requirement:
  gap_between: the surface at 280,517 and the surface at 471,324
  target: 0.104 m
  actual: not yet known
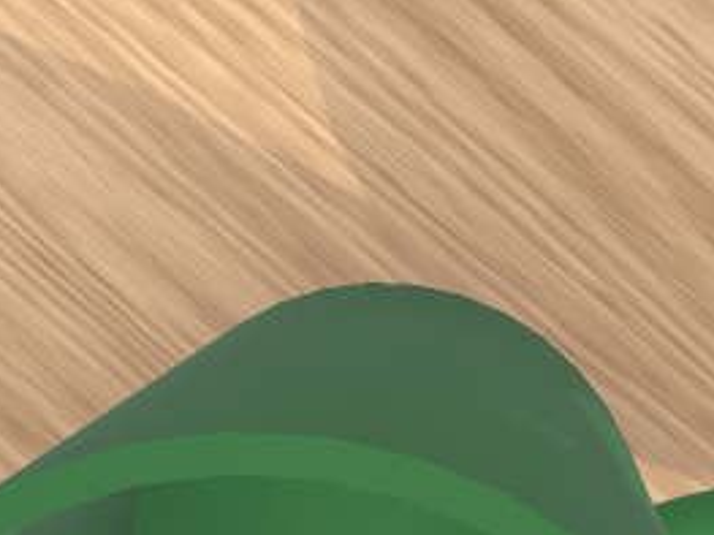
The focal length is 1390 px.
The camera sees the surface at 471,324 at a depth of 0.177 m.
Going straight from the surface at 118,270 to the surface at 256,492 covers 0.039 m.
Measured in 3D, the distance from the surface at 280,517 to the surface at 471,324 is 0.049 m.
